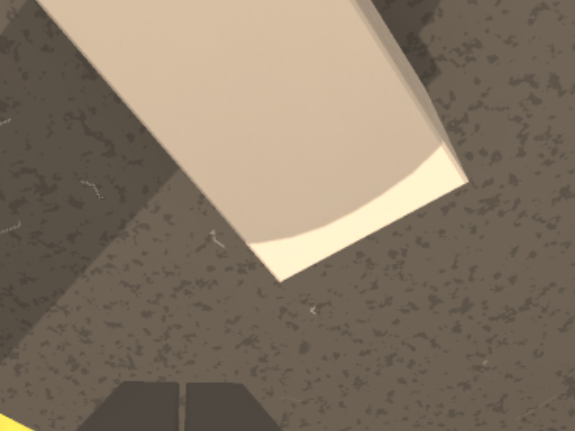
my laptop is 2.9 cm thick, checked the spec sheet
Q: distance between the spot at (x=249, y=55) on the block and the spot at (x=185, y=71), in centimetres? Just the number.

1.3

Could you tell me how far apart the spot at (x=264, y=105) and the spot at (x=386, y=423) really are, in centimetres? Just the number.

17.3

